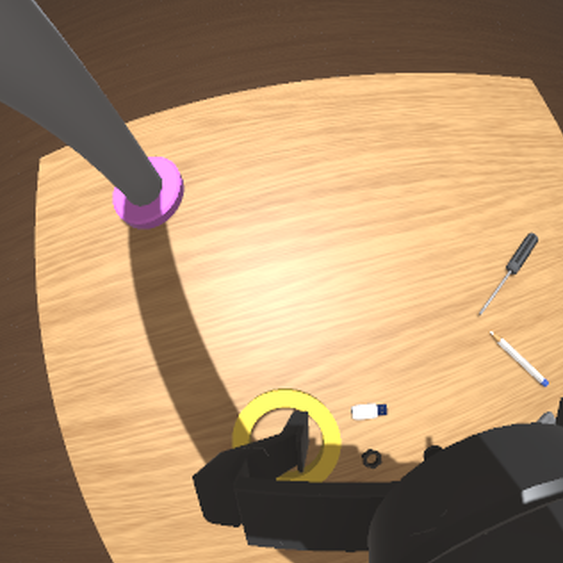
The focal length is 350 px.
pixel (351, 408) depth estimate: 35 cm
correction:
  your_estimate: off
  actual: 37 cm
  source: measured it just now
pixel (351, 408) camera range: 37 cm
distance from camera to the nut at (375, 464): 35 cm
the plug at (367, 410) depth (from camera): 36 cm
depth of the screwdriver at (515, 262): 39 cm
